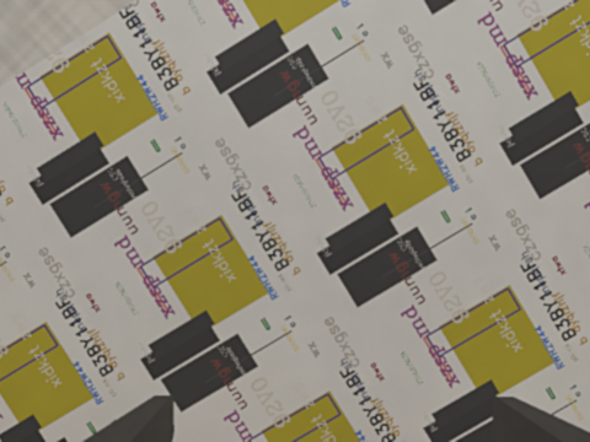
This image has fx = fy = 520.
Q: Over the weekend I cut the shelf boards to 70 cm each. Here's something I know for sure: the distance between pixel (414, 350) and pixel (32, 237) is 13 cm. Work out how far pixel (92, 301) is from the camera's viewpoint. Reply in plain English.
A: The camera is 16.8 cm from pixel (92, 301).
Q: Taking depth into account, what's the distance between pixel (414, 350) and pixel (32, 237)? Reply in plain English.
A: I get 13 cm.
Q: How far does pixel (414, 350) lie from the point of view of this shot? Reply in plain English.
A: 17 cm from the camera.
